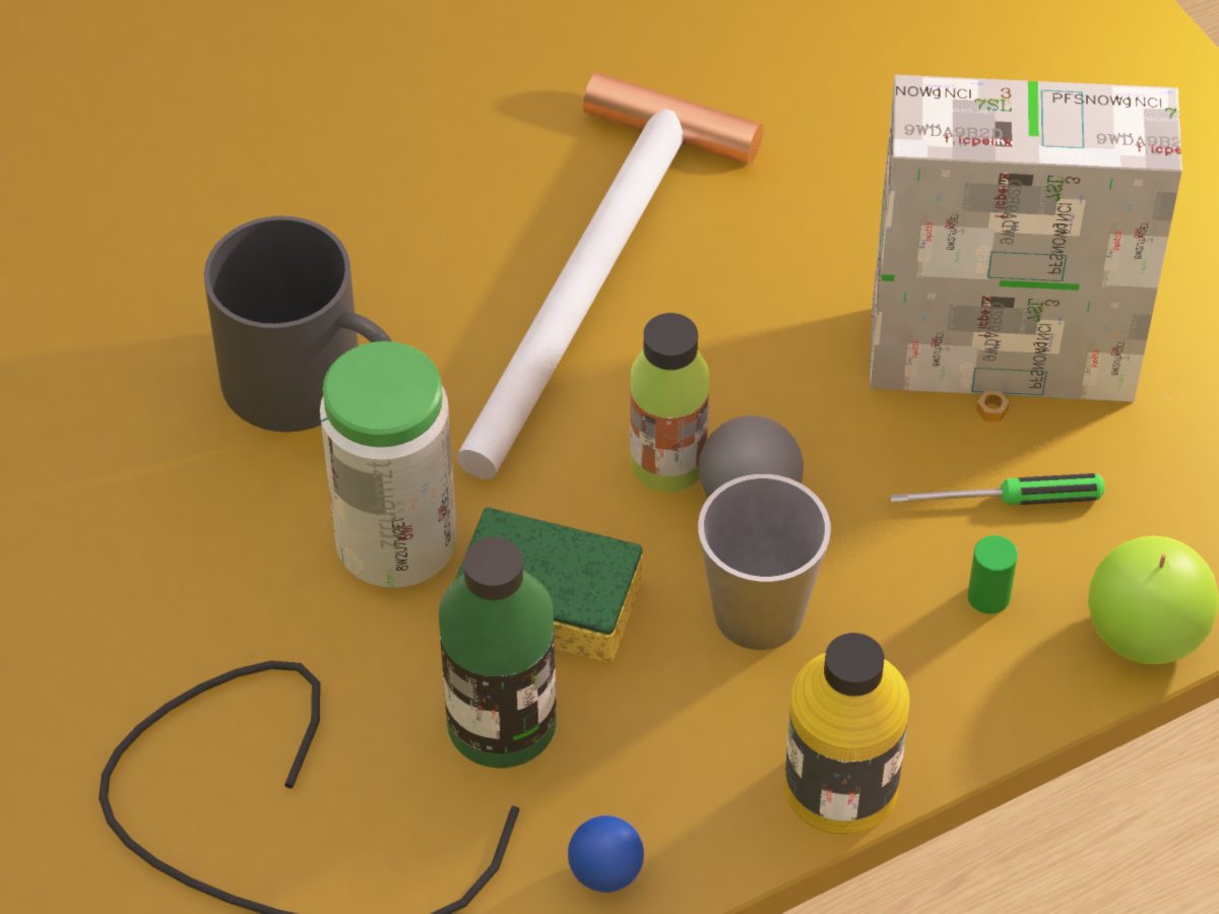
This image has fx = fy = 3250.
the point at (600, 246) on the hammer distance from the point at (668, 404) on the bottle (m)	0.2
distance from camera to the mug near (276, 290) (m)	1.9
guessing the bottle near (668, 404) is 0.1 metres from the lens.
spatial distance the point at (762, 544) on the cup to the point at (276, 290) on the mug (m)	0.3
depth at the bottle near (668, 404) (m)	1.8
